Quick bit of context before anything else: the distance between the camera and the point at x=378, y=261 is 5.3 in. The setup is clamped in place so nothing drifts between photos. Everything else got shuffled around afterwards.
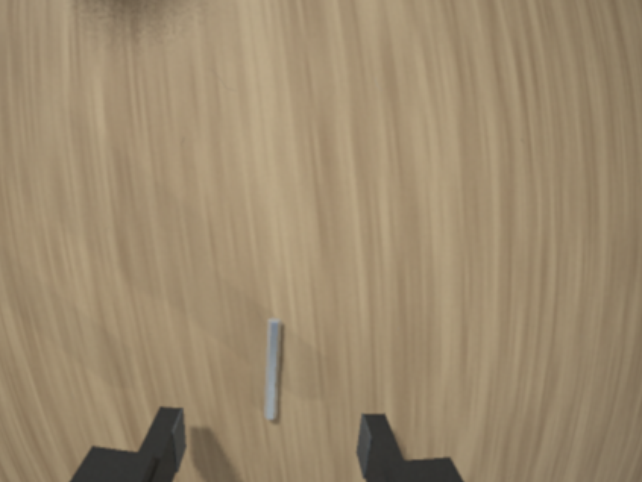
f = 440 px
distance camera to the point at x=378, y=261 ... 5.3 in
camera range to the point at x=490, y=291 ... 5.5 in
